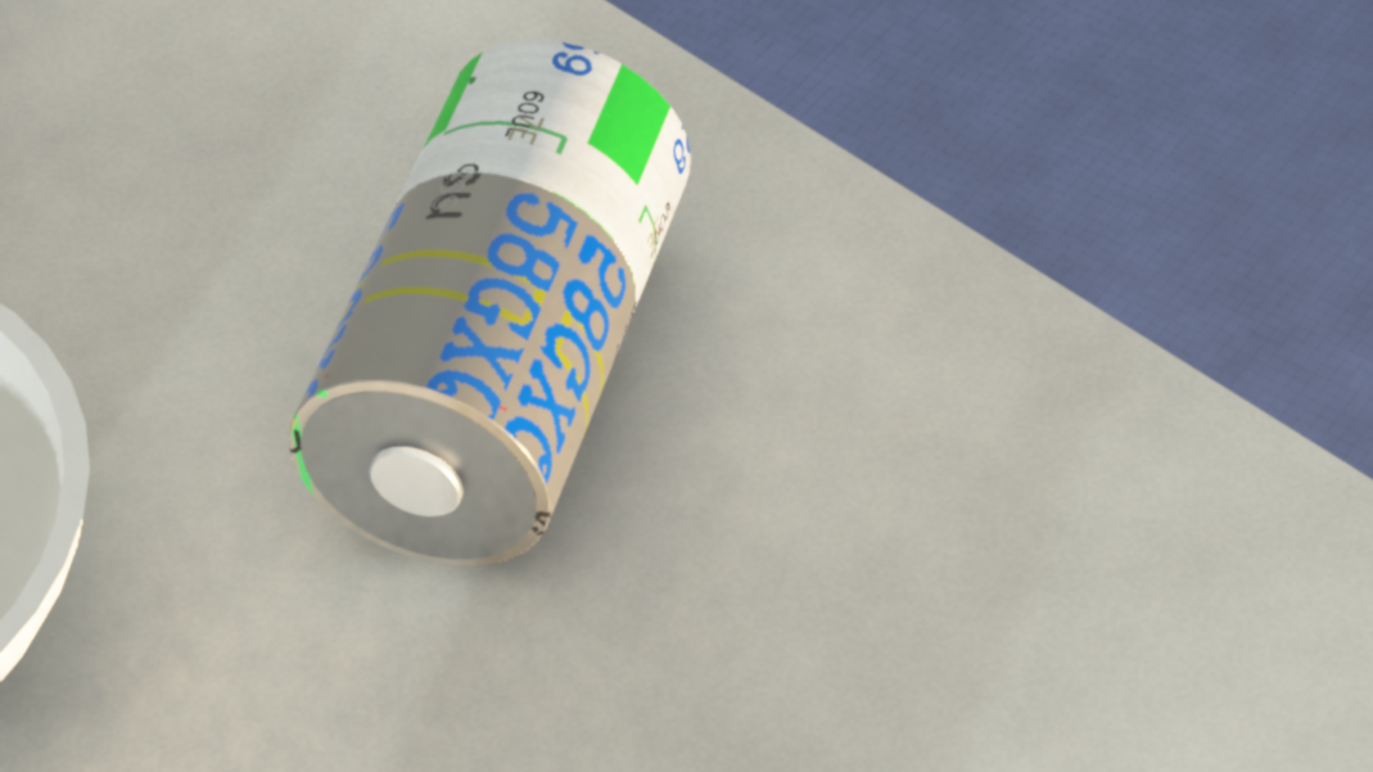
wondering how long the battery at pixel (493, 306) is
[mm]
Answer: ~69 mm.
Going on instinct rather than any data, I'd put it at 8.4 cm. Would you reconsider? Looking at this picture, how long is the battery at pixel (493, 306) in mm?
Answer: ~69 mm.
